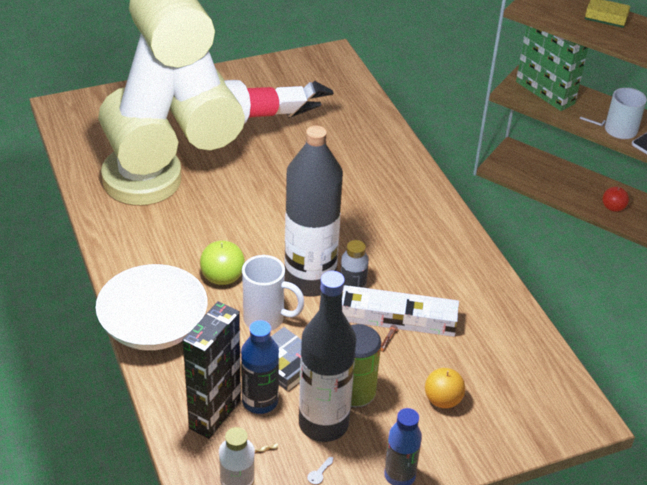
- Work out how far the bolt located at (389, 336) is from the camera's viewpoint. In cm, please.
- Approximately 181 centimeters
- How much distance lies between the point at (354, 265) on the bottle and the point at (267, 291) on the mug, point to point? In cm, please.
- Approximately 17 centimeters
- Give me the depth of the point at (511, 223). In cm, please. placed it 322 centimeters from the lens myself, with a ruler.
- 322 centimeters
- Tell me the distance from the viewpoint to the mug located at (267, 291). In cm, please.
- Approximately 181 centimeters
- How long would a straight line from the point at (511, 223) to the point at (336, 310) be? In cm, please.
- Approximately 175 centimeters
